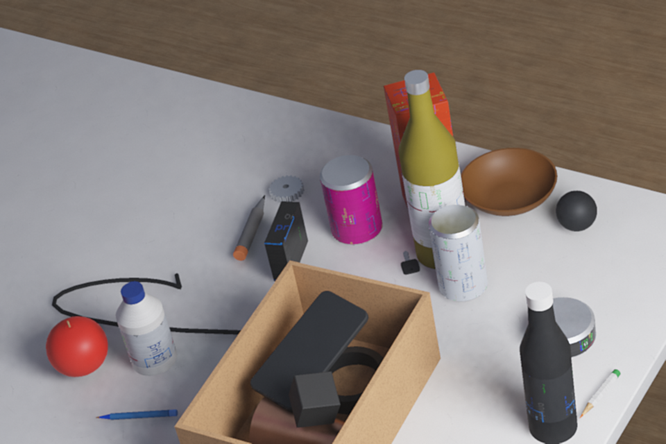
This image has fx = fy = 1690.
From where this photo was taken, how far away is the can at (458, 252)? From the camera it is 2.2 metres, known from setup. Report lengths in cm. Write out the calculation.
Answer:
Distance from the camera = 220.0 cm (given)
Answer: 220.0 cm
